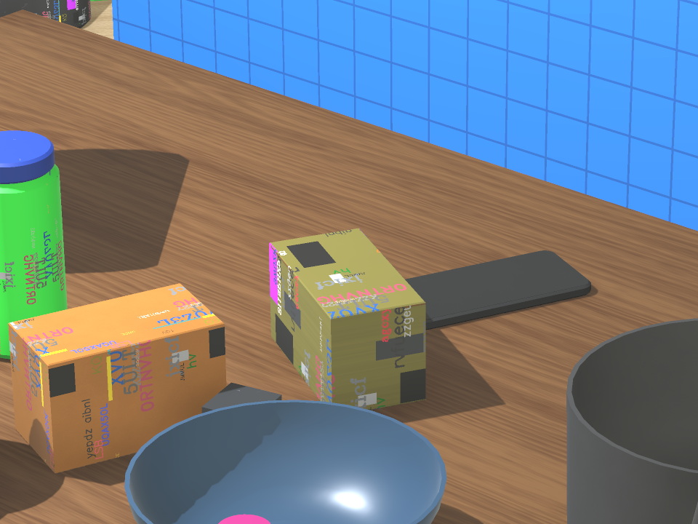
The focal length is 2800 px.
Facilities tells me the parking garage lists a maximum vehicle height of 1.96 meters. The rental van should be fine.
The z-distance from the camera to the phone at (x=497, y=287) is 2.02 meters.
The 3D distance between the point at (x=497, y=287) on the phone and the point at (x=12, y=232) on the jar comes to 0.36 meters.
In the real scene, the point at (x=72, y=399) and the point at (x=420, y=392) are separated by 0.24 meters, point to point.
